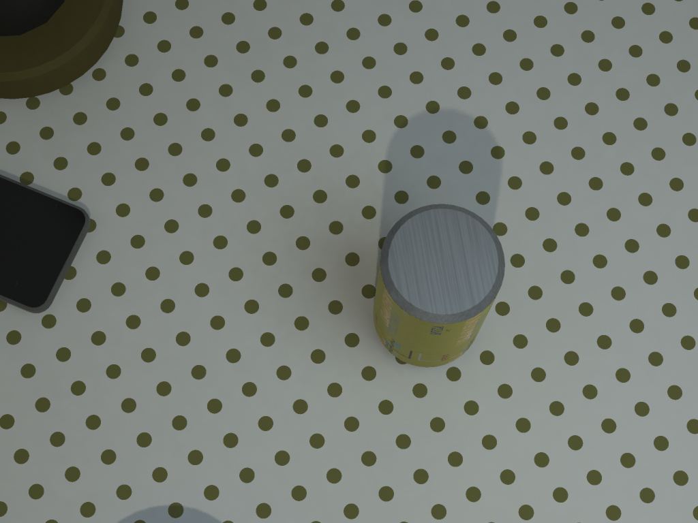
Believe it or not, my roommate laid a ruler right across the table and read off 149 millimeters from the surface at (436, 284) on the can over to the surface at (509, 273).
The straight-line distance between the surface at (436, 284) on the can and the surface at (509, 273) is 149 millimeters.
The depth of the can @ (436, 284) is 692 millimeters.
